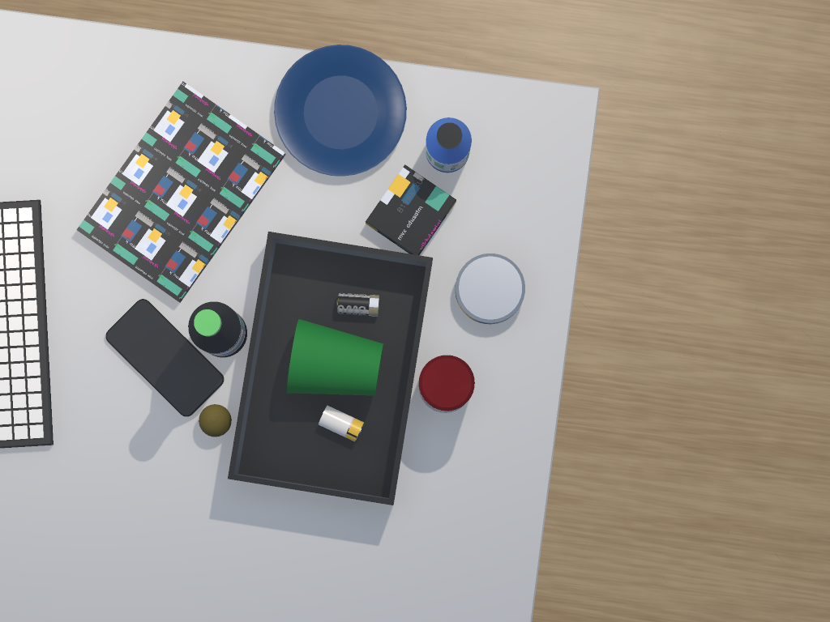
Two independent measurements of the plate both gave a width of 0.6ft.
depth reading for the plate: 11ft
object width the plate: 0.6ft
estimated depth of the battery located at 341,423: 10.8ft
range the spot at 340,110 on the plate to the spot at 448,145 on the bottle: 0.8ft
